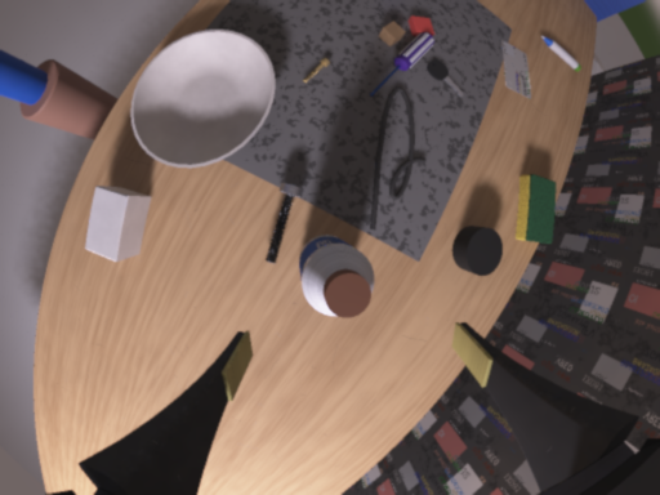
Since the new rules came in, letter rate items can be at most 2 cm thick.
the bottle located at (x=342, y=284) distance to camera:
17.5 cm
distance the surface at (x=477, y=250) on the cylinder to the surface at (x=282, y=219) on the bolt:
21.1 cm
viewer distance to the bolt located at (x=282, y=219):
26.5 cm
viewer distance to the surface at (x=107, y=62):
89.5 cm
